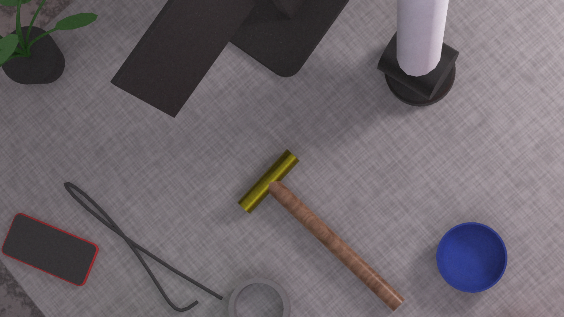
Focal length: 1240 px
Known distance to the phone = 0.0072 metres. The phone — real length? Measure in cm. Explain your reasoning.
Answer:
0.0072 metres can't be right, so I'll go by the picture.
Depth ≈ 191.3 cm
Edges: (8, 232), (91, 267)
Span in pixels = √((91 - 8)² + (267 - 232)²) = 90 px
Actual span = depth × span in pixels / focal length = 191.3 × 90 / 1240 = 13.9 cm
